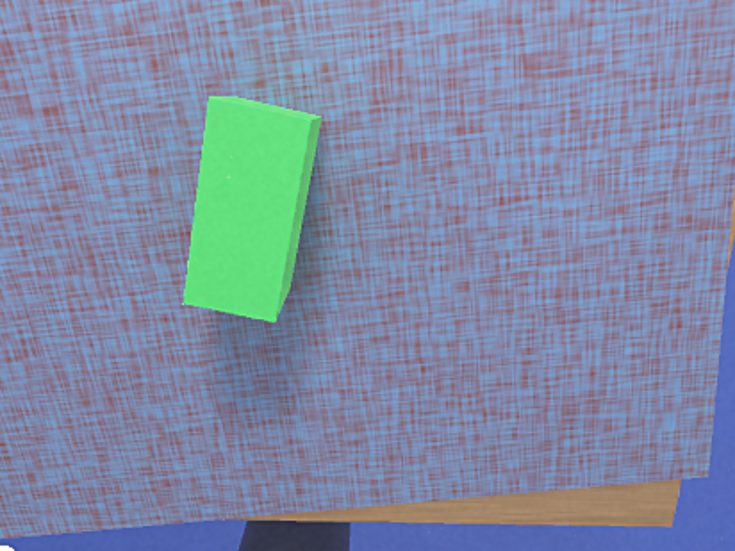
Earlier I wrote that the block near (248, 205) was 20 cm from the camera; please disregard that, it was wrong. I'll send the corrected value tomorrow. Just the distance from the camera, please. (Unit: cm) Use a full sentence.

The camera depth at the block near (248, 205) is 26.3 cm.

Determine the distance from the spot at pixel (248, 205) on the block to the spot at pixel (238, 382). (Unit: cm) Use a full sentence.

Measured point to point, the spot at pixel (248, 205) on the block and the spot at pixel (238, 382) are 12.5 cm apart.

